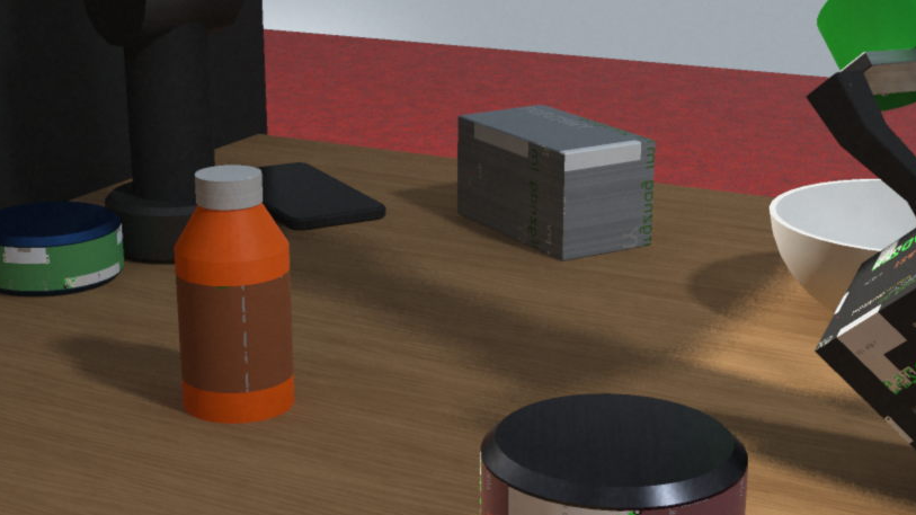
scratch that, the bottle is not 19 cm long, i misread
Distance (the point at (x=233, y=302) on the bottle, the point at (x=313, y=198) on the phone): 36.6 cm
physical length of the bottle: 11.7 cm
